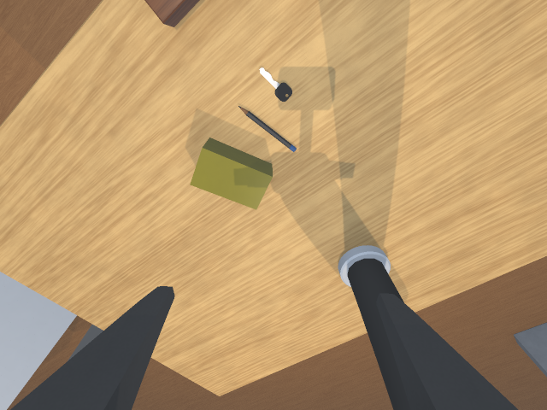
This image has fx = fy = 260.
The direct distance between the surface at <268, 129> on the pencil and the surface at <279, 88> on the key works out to 5 cm.
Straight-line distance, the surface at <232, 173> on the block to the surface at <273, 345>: 45 cm.
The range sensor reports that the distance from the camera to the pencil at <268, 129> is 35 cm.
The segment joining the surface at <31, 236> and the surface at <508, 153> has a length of 77 cm.
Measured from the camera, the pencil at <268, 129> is 35 cm away.
